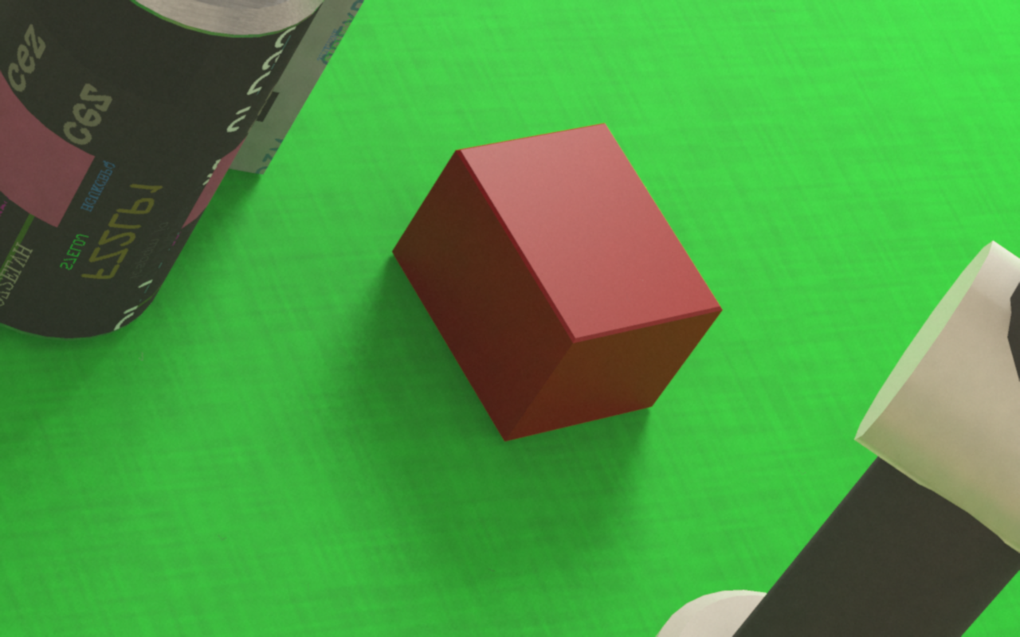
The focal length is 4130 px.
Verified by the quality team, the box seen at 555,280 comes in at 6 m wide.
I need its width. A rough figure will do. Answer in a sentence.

It looks closer to 6 centimetres, so I'd double-check that 6 m.

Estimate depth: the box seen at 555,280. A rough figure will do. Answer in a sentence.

Its depth is about 102 centimetres.

